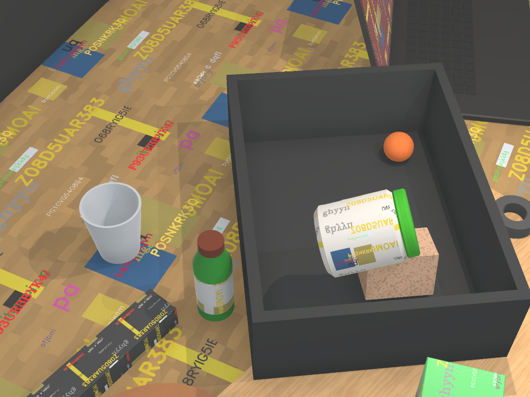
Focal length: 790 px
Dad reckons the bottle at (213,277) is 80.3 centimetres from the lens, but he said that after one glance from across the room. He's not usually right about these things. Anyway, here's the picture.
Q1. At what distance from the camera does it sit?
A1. 88.6 centimetres.

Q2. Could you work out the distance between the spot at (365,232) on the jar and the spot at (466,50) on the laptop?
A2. 56.9 centimetres.

